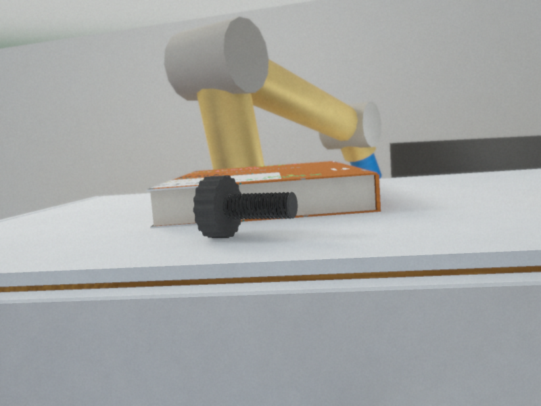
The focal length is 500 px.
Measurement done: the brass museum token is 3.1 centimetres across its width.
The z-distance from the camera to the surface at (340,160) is 396.1 centimetres.
